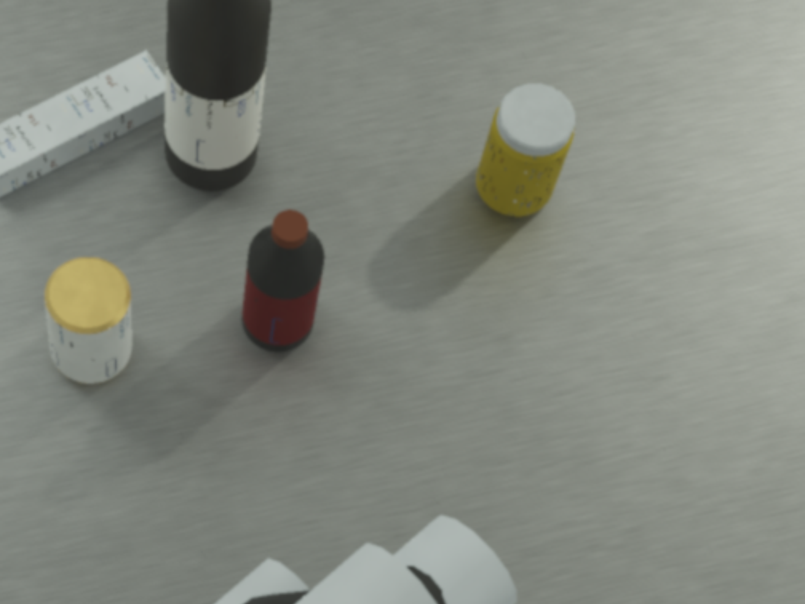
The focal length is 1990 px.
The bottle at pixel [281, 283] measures 0.06 metres across.
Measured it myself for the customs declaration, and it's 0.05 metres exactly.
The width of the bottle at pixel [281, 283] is 0.05 metres.
